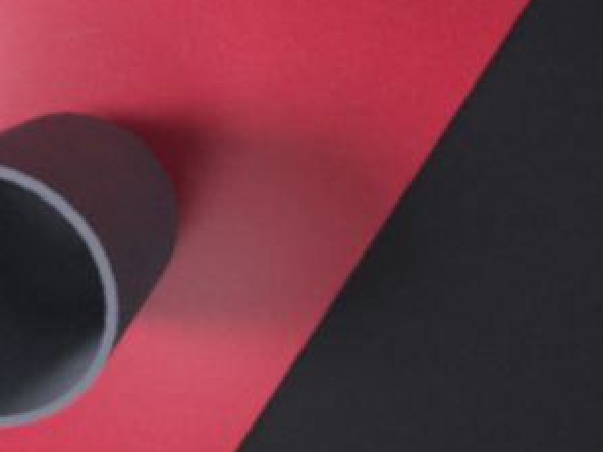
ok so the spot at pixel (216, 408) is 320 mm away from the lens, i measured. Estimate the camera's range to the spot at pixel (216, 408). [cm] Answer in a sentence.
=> The camera is 32 cm from the spot at pixel (216, 408).
